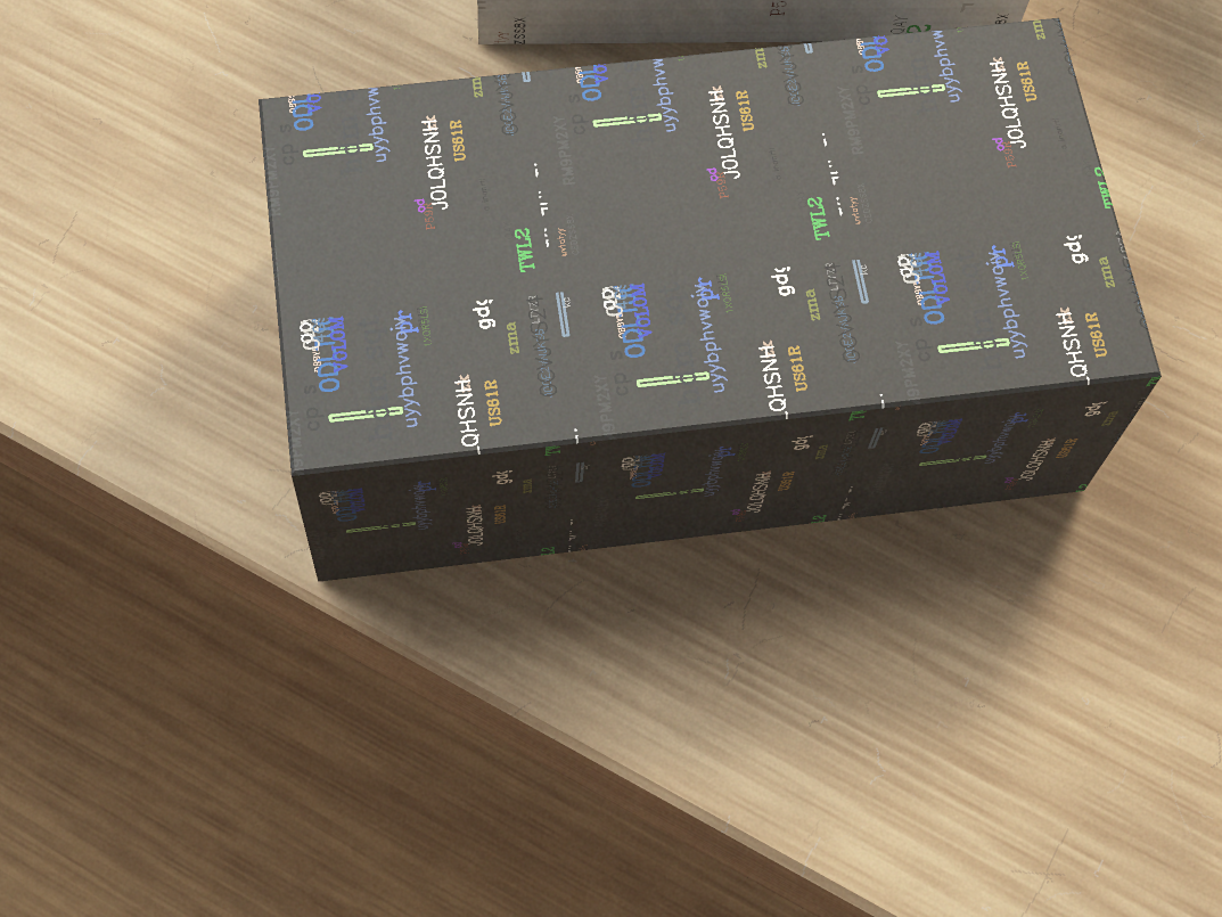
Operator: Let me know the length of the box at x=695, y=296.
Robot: 18.2cm
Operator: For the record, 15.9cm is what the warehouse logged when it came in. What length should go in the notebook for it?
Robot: 15.9cm
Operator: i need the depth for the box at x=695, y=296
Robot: 37.5cm
